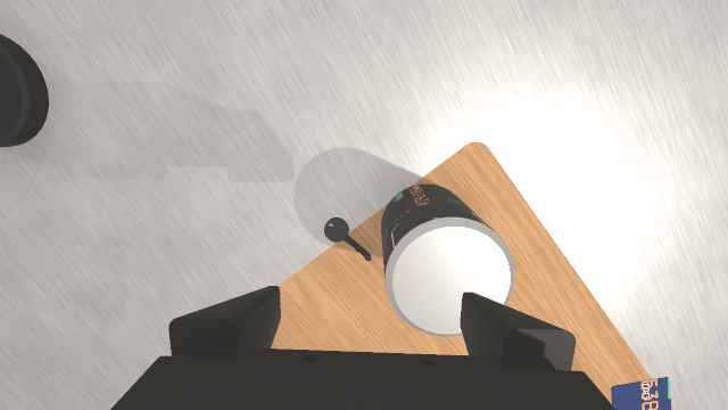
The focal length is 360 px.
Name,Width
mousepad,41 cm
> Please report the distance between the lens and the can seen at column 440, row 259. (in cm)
Approx. 20 cm
